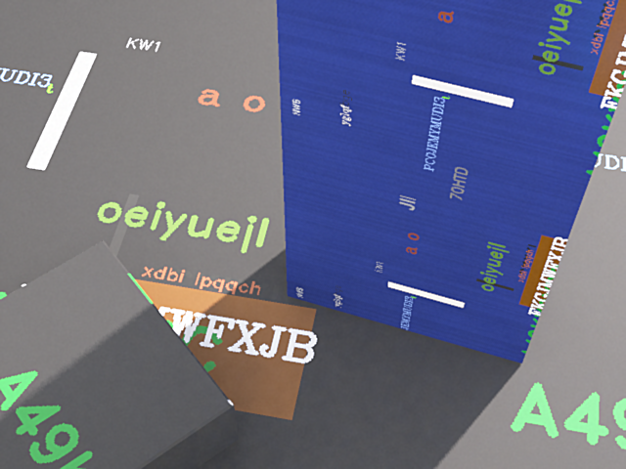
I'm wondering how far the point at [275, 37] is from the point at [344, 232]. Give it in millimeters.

158 millimetres

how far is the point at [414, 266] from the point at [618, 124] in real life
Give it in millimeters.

147 millimetres

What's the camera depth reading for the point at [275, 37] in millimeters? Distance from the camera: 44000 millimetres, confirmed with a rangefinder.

44000 millimetres can't be right. It looks like about 454 millimetres.

